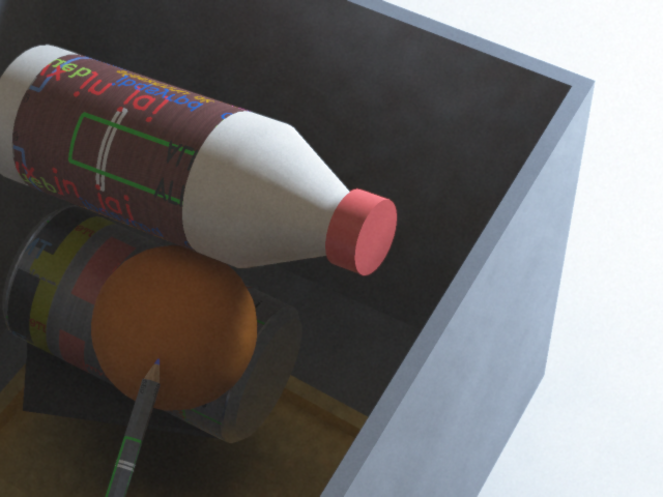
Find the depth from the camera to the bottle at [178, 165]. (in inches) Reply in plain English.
24 inches or so.
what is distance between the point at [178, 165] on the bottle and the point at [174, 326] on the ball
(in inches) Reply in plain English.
Straight line: 2.4 inches.
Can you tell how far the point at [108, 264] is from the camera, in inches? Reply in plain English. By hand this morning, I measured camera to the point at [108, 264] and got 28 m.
I think there's been a mix-up: it looks like 27.5 inches, not 28 m.
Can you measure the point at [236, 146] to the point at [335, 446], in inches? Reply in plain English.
approx 8.7 inches
